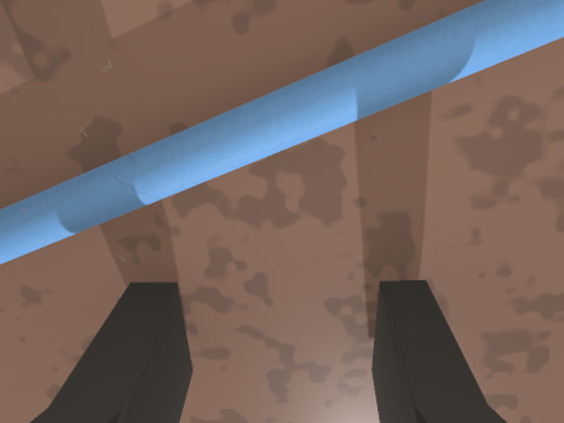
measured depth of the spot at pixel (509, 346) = 8.3 centimeters.
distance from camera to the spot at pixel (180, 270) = 8 centimeters.
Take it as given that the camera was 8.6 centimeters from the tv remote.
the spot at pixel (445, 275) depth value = 7.7 centimeters.
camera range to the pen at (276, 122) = 5.9 centimeters.
